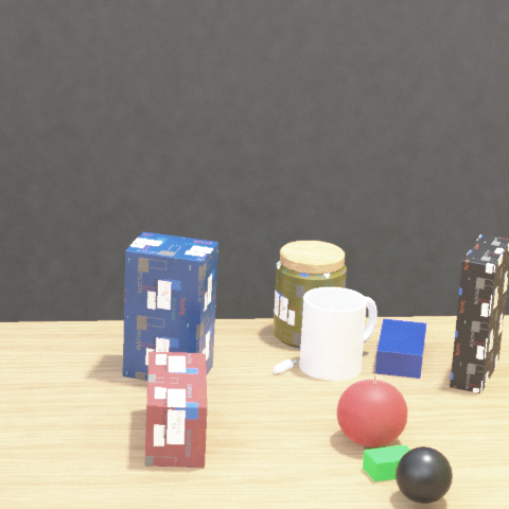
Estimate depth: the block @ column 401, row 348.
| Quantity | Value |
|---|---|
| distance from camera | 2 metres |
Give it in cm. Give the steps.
Depth ≈ 200.0 cm (as stated)
There's nothing to calculate: the depth is 200.0 cm.
